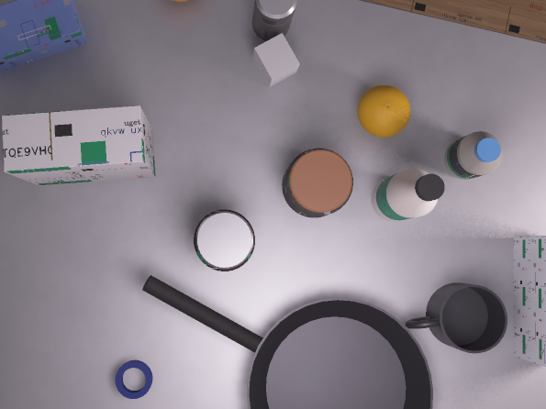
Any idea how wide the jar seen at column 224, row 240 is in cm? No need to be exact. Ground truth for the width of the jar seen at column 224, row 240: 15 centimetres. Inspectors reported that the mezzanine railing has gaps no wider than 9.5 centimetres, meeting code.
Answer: 15
